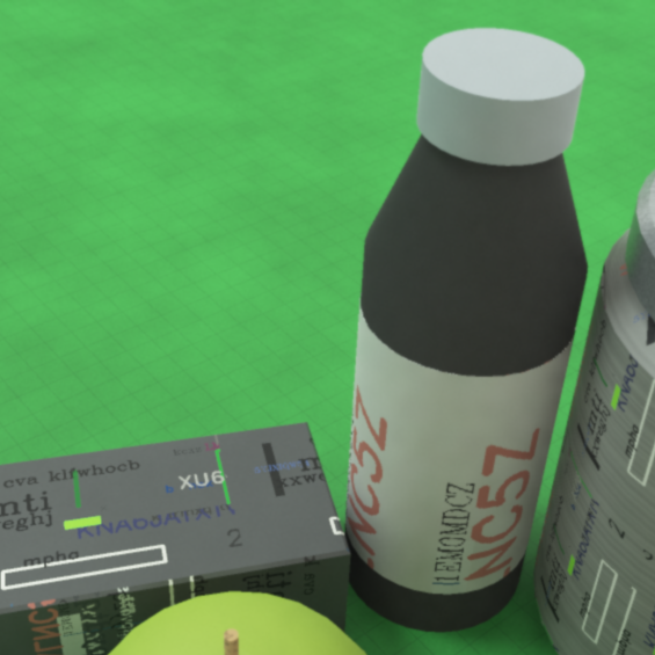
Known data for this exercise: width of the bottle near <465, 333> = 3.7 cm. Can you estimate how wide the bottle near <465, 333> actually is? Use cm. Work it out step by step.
Real size ≈ 3.7 cm (given)
No estimate is needed, so the answer is 3.7 cm.
